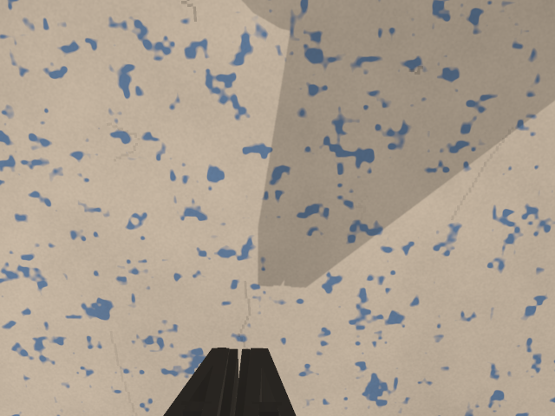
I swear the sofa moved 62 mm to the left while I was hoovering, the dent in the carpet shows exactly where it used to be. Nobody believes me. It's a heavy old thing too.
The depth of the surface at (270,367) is 122 mm.
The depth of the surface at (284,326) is 160 mm.
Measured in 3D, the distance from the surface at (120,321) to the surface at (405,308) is 77 mm.
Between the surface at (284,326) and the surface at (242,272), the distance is 19 mm.
